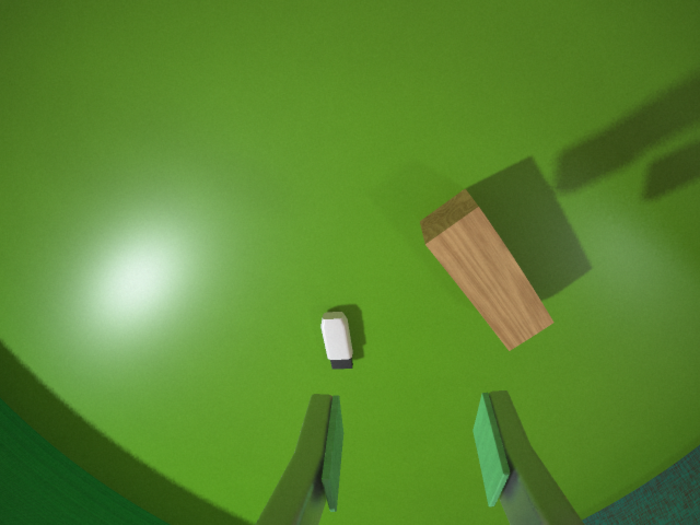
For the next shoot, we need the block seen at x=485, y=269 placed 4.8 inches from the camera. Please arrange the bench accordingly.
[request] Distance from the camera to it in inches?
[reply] 7.6
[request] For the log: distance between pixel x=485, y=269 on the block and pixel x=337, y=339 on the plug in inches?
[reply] 4.3
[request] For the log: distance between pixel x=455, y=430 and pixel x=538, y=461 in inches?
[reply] 8.8
